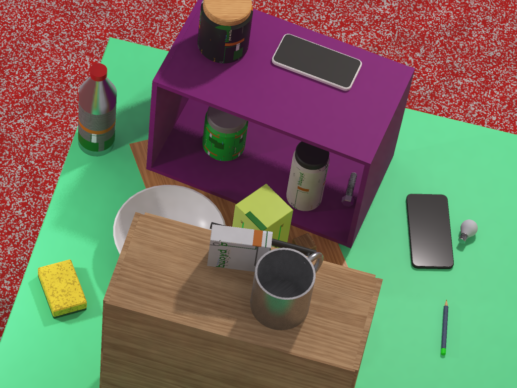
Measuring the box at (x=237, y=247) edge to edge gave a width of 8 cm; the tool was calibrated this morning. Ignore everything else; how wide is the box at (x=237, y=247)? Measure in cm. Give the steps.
Physical size = 8.0 cm, as given
There's nothing to calculate: the width is 8.0 cm.
